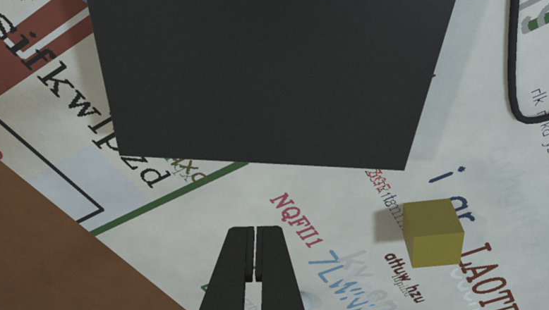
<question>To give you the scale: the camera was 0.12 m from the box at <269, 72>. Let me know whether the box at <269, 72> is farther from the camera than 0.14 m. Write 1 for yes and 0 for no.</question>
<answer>0</answer>
